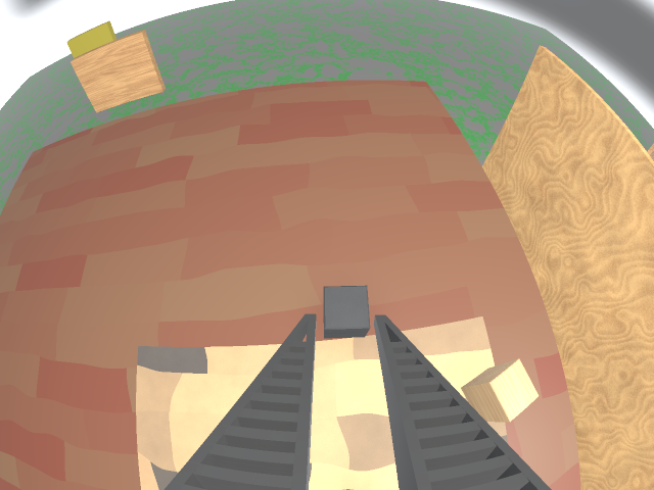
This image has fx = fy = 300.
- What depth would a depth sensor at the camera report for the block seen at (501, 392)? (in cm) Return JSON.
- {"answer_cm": 18.4}
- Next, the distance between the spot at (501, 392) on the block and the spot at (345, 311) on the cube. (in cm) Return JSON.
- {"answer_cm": 14.4}
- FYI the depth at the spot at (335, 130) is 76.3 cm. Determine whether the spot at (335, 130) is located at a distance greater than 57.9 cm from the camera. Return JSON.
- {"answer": true}
